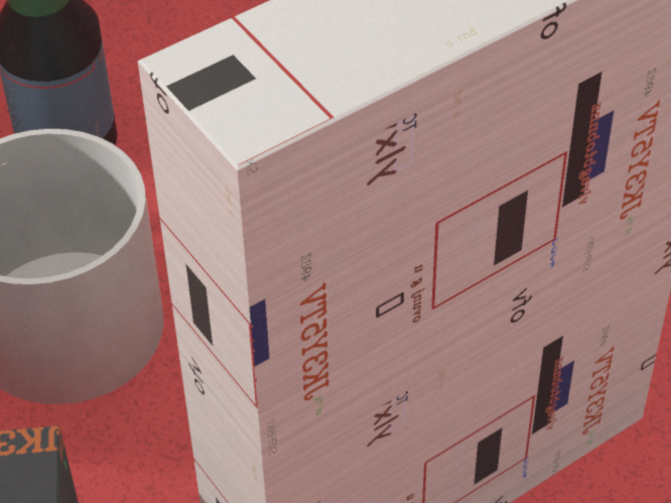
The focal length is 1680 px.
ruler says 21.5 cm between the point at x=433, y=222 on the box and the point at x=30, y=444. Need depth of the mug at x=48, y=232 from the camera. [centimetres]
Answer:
around 80.6cm
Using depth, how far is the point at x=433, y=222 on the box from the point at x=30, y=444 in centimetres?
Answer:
21.5cm
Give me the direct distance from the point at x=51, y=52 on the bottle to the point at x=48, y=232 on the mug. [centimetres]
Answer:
around 8.5cm
